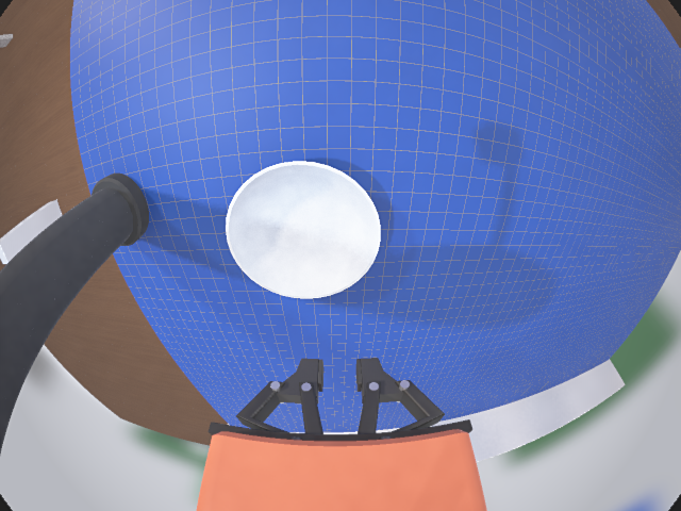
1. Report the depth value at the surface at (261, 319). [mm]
338 mm.
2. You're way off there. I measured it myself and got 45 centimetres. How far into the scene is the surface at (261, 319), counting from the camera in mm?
450 mm.
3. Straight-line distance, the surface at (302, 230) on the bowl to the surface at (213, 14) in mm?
316 mm.
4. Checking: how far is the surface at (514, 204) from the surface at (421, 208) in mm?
162 mm.
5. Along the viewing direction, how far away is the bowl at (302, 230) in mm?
347 mm.
